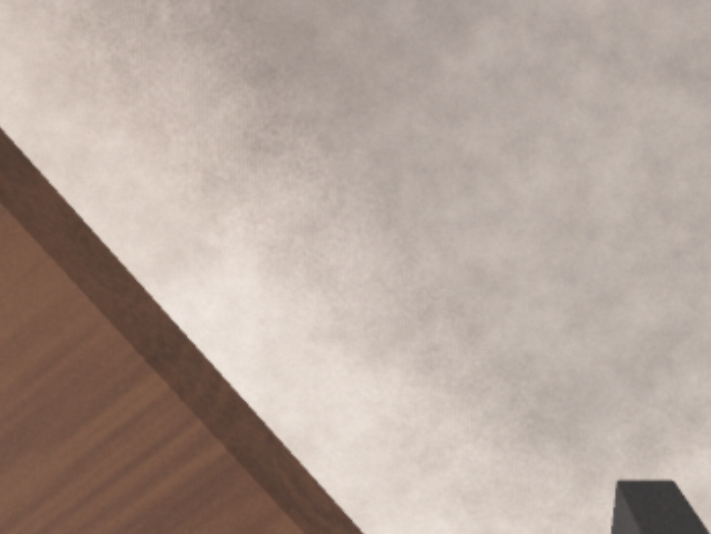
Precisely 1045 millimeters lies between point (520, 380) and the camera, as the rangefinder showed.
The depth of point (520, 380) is 1045 millimeters.
